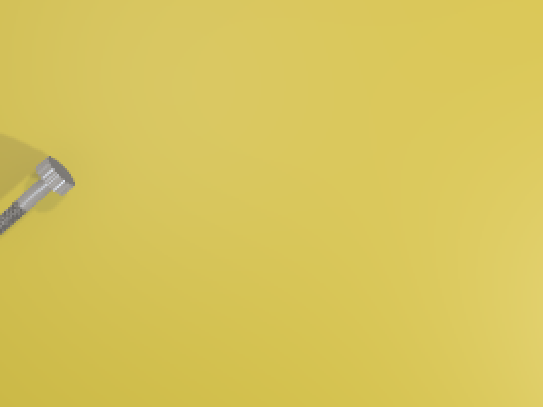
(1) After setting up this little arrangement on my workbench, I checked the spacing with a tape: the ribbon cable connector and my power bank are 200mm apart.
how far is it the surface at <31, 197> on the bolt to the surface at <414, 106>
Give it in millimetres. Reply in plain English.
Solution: The 3D distance between the surface at <31, 197> on the bolt and the surface at <414, 106> comes to 148mm.
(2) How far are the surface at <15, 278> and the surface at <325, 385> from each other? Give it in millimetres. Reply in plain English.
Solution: The segment joining the surface at <15, 278> and the surface at <325, 385> has a length of 139mm.
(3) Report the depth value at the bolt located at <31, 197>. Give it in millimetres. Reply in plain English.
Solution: The scene depth at the bolt located at <31, 197> is 222mm.
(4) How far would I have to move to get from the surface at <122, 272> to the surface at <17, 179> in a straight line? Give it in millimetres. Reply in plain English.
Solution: The distance from the surface at <122, 272> to the surface at <17, 179> is 54mm.
